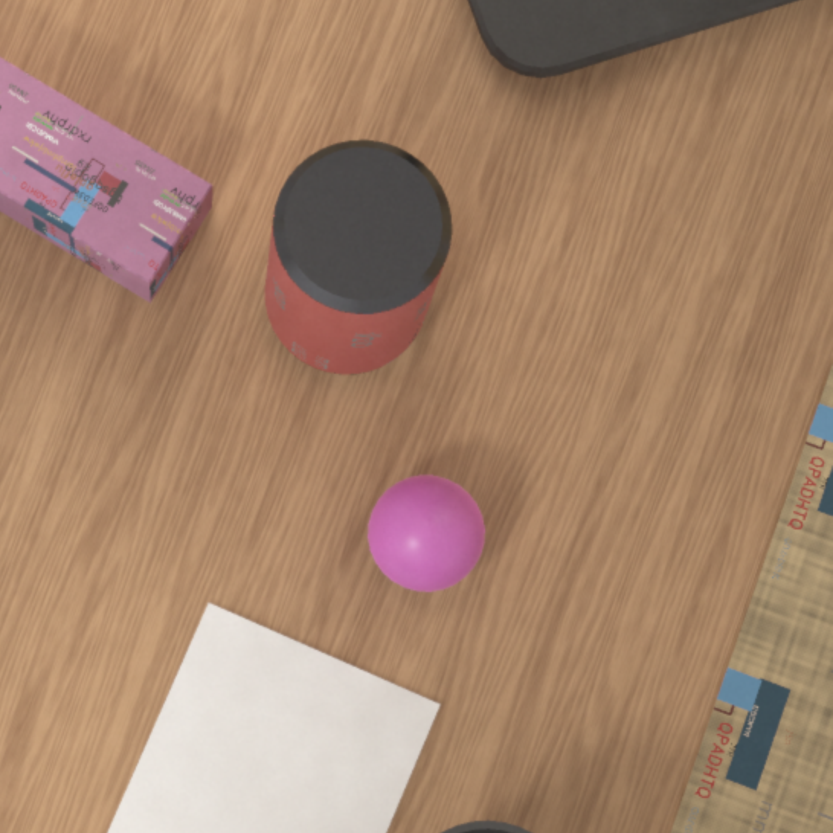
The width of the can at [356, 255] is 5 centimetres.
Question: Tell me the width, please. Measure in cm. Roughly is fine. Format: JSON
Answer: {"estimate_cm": 5}

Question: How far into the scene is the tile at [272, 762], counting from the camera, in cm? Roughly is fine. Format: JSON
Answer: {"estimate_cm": 92}

